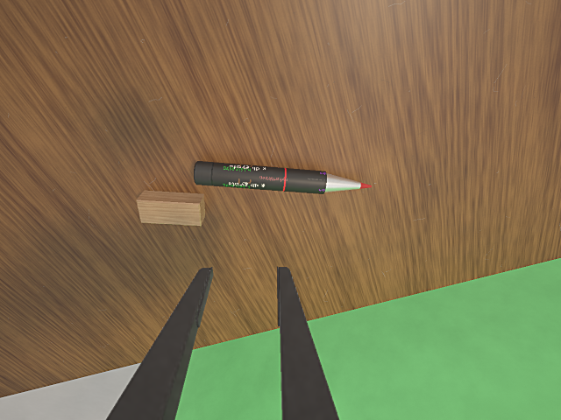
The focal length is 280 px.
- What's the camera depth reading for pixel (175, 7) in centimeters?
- About 16.9 cm.
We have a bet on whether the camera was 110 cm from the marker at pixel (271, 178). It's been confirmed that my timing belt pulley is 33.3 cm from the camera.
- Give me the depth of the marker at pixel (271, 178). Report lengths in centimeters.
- About 21 cm.
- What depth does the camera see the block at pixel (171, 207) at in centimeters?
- About 21.9 cm.
